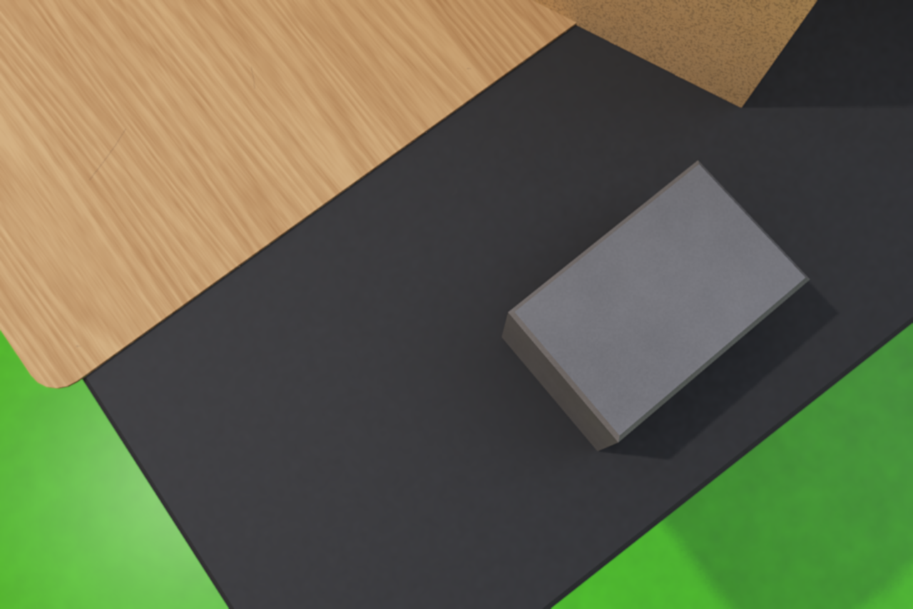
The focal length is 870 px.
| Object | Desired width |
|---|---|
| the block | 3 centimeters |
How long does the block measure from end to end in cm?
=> 8.4 centimeters
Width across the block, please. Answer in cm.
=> 5 centimeters
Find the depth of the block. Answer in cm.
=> 26.2 centimeters
